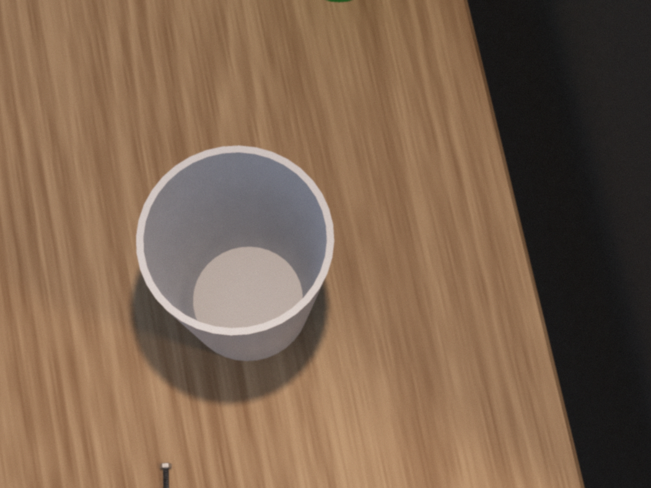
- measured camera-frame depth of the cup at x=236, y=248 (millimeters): 820
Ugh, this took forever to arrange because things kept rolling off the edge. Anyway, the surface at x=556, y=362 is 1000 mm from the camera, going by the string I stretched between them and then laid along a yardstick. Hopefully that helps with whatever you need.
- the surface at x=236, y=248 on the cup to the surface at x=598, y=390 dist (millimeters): 221
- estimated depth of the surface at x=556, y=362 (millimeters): 1000
